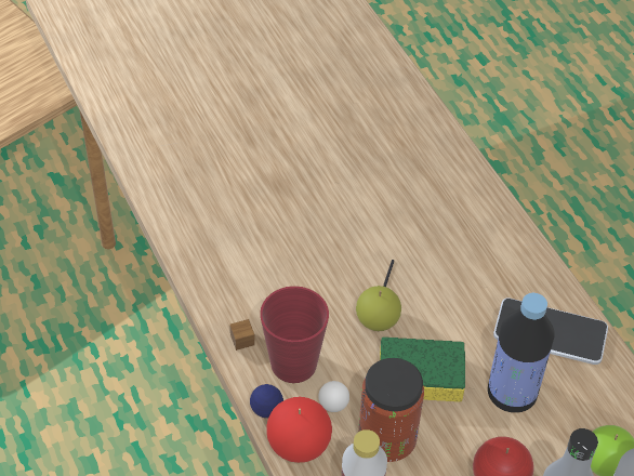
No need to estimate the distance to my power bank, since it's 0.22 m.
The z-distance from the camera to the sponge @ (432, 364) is 1.7 m.
